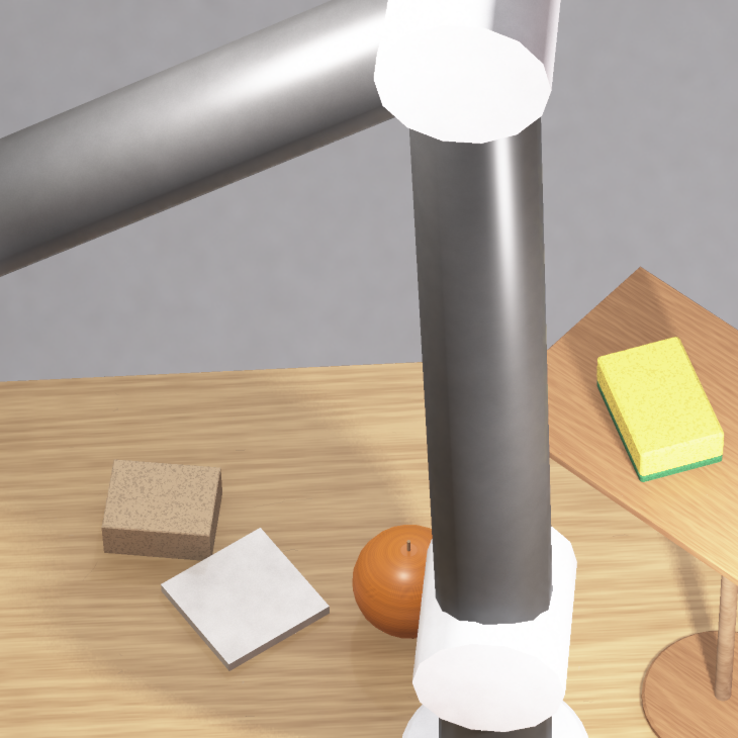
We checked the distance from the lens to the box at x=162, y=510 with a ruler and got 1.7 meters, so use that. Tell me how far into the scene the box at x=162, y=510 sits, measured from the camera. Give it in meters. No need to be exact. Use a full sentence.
In camera coordinates, the box at x=162, y=510 has a depth of 1.7 meters.
